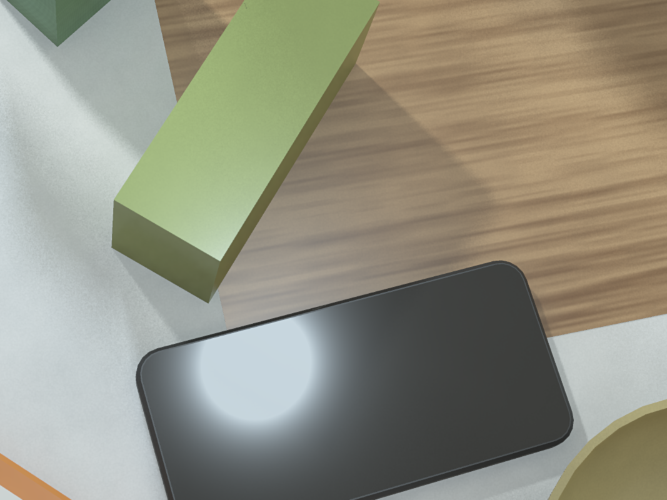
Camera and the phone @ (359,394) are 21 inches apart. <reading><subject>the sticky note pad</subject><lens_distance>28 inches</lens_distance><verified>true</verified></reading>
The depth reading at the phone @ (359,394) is 21 inches.
